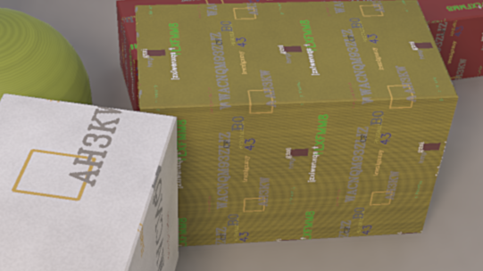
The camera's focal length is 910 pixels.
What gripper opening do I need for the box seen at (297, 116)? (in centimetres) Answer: 10.2
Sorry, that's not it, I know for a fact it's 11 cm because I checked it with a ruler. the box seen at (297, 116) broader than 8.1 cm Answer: Yes.
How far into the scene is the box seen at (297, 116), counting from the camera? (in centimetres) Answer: 35.5
